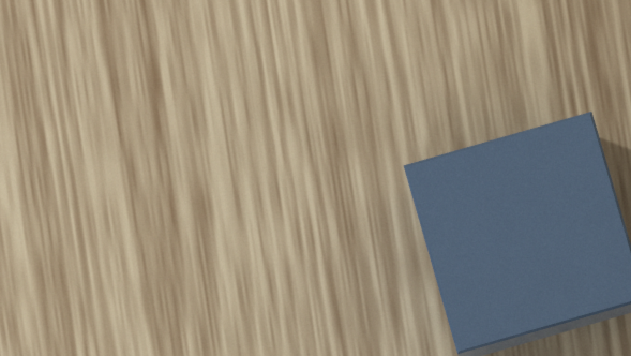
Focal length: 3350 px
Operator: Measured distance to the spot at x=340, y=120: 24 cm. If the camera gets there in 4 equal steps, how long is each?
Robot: 6 cm
